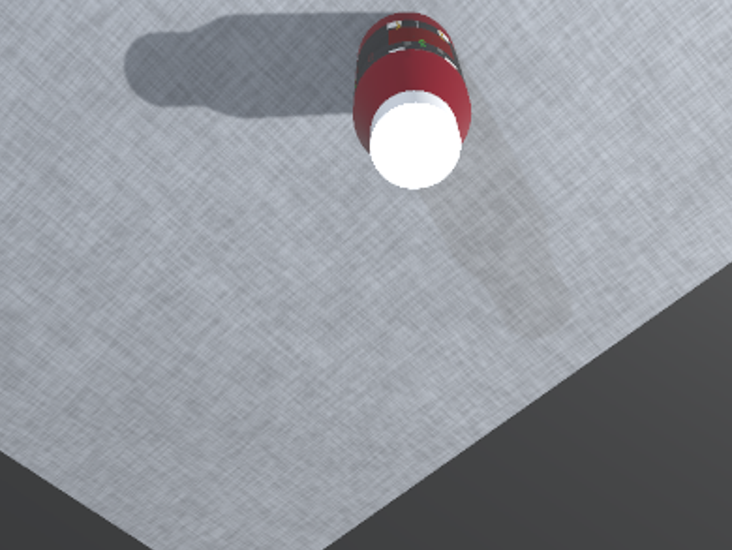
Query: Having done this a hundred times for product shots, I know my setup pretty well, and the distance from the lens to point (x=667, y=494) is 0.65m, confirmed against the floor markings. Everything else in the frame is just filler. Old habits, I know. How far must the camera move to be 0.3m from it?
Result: 0.35m.
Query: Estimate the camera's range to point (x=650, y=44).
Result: 0.48m.
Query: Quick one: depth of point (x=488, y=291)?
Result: 0.562m.
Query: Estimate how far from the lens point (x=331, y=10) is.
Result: 0.474m.
